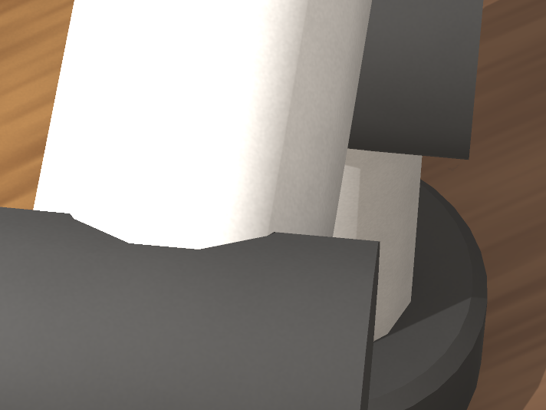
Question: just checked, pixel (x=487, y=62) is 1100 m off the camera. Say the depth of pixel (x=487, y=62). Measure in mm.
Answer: About 1098 mm, going by the photo. Is 1100 m a typo?

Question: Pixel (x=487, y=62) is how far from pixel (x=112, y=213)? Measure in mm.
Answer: 428 mm

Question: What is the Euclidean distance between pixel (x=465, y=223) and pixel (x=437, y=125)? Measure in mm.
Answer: 124 mm

